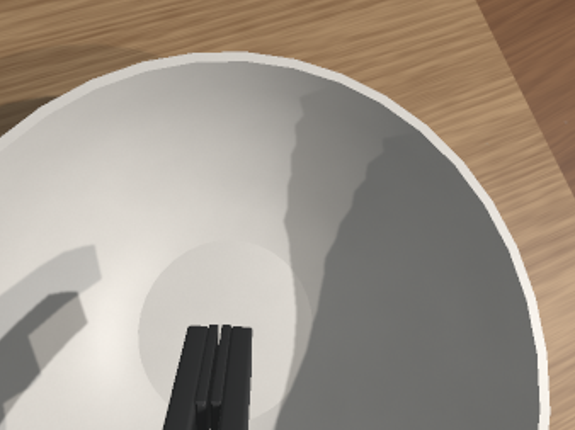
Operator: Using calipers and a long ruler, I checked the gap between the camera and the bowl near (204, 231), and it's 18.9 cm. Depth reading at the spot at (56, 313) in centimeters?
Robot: 16.3
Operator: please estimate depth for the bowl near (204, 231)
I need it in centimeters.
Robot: 18.9
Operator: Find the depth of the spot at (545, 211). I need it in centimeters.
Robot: 22.3
